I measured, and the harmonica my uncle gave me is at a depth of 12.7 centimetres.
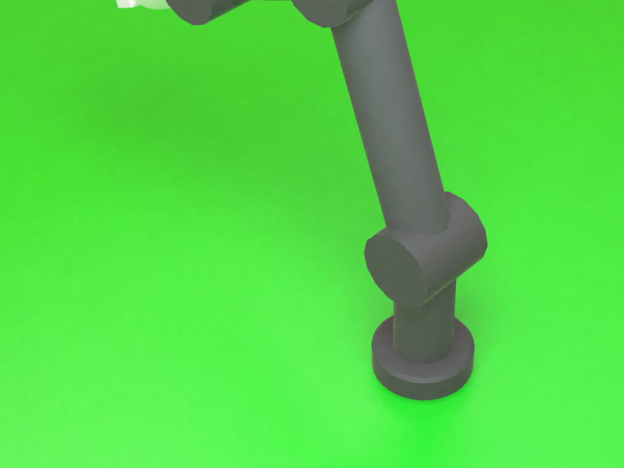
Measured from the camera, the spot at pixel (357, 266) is 146.5 centimetres away.
